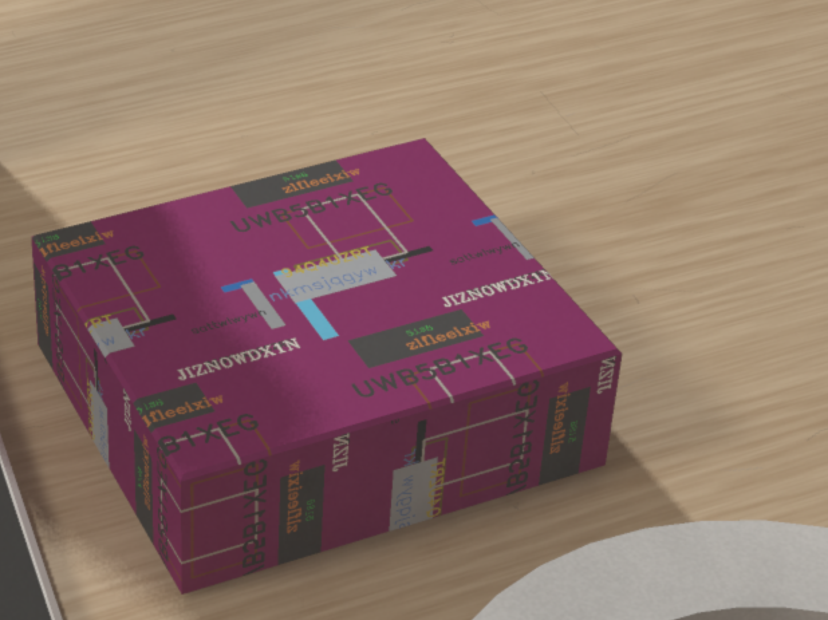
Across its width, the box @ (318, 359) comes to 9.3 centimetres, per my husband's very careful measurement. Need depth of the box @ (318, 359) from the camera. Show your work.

True size = 9.3 cm (given)
Edges: (84, 422), (554, 278)
Size in pixels = sqrt((554 - 84)^2 + (422 - 278)^2) = 492 px
Focal length ≈ 2150 px
Distance from the camera = focal length * true size / size in pixels = 2150 * 9.3 / 492 = 40.6 cm
